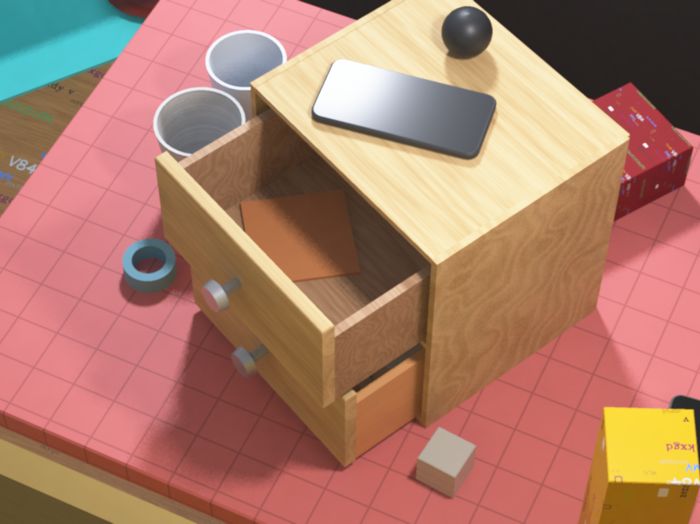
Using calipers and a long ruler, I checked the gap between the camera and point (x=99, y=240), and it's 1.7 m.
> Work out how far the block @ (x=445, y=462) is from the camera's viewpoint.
1.52 m.
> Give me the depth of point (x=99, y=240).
1.7 m.
